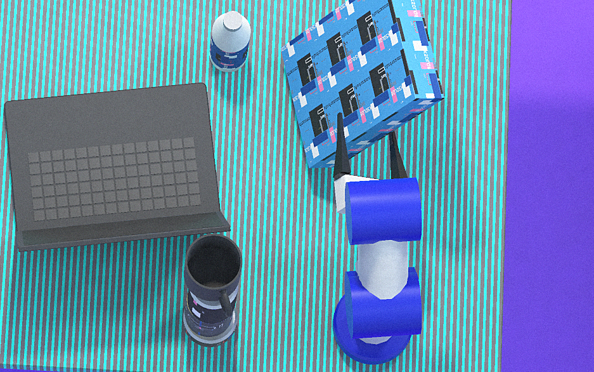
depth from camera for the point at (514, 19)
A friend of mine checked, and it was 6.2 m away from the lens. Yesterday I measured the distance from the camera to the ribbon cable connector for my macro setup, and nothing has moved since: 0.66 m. 6.2 m.
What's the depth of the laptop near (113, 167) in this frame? The depth is 5.33 m.
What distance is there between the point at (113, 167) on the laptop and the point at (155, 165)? I get 0.07 m.
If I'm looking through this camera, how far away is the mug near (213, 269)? It's 5.05 m away.
